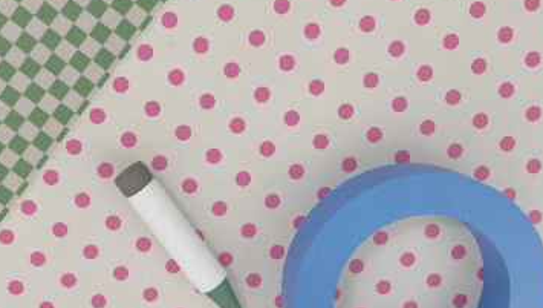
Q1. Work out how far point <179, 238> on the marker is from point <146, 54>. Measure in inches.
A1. approx 3.1 in

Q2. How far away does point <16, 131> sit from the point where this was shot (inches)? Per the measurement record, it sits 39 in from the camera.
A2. That's 39 in.

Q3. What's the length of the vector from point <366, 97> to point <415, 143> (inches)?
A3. 1.2 in

